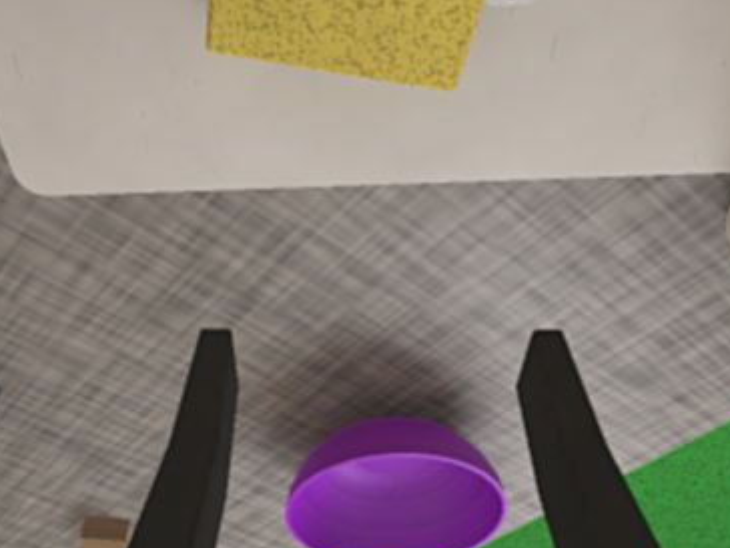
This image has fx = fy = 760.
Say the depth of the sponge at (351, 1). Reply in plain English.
Approximately 11.1 inches.
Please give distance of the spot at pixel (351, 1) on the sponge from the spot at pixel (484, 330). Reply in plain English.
Just about 9 inches.
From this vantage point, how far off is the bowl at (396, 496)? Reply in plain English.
The depth is 21.8 inches.
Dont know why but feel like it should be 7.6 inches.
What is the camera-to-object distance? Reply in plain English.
Close to 21.8 inches.
